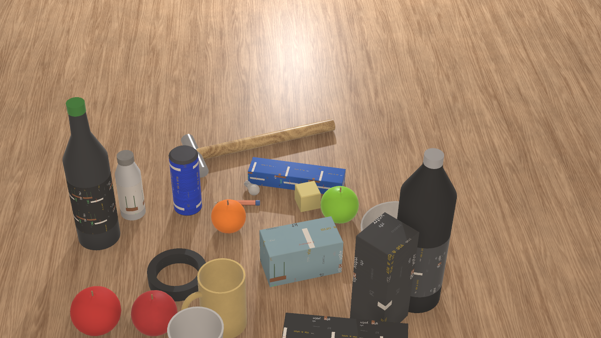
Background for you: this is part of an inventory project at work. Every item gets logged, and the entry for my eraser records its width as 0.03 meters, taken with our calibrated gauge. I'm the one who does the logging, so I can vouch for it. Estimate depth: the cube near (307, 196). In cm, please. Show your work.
Real span ≈ 5.0 cm
Edges: (294, 199), (320, 193)
Span in the image = √((320 − 294)² + (199 − 193)²) = 27 px
Focal length ≈ 900 px
Depth = focal length × real span / span in the image = 900 × 5.0 / 27 = 166.7 cm
